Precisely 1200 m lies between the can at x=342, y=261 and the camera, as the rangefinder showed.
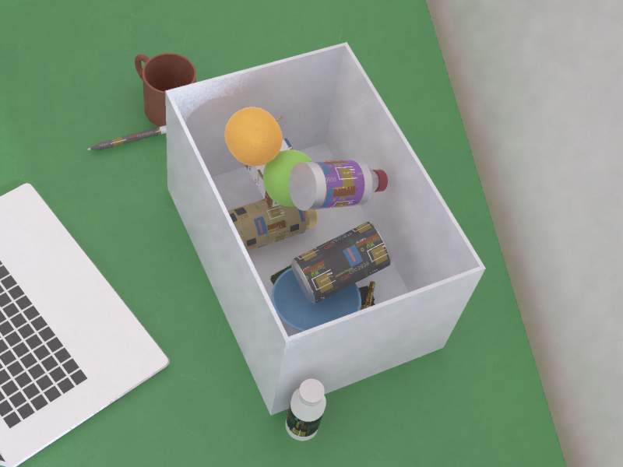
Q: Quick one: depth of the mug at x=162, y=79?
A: Around 1478 millimeters
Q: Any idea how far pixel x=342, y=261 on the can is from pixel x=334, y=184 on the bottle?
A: Around 110 millimeters
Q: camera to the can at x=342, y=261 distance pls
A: That 1200 m doesn't fit this picture. I'd estimate 1245 millimeters.
